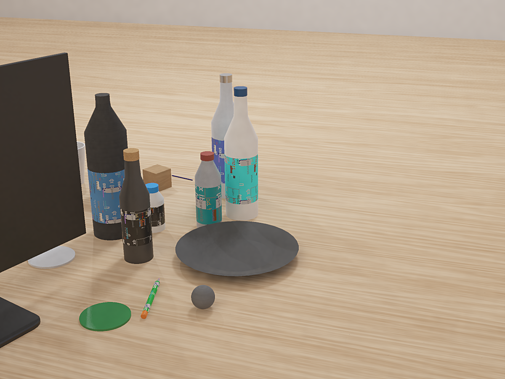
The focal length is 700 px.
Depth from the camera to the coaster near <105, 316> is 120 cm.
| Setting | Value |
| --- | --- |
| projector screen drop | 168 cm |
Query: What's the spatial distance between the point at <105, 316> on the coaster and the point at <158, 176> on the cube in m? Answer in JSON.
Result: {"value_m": 0.58}
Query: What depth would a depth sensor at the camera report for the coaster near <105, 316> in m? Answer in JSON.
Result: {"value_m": 1.2}
